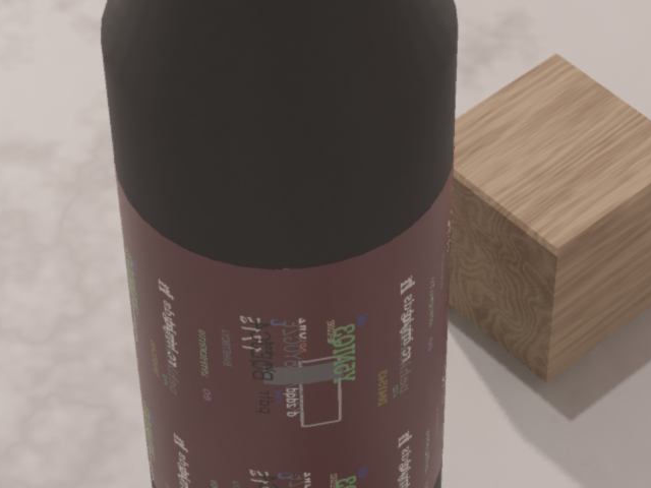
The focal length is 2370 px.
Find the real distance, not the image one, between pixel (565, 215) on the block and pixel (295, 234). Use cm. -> 16.2 centimetres.
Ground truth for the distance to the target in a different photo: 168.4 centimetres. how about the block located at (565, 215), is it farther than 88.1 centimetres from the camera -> No.
